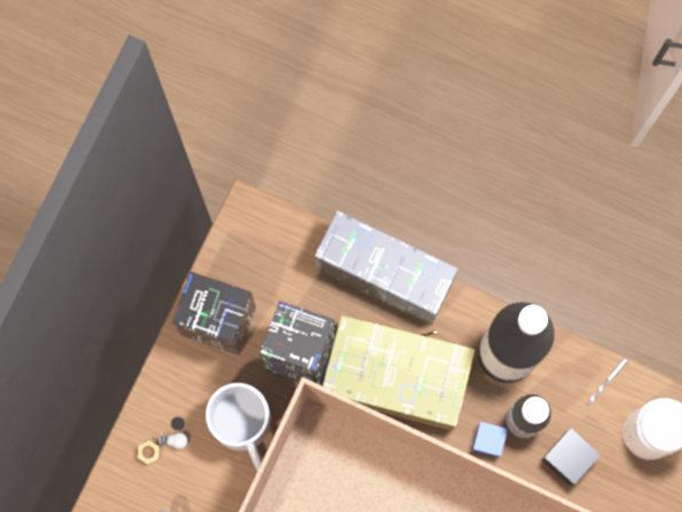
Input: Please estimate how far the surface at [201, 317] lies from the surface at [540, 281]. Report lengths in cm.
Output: Approx. 112cm
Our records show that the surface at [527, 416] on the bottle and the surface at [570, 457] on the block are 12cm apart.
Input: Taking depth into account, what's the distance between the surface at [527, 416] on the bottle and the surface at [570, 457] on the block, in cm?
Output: 12cm
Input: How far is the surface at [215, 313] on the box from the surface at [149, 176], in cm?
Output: Approx. 20cm
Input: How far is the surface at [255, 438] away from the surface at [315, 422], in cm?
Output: Approx. 11cm
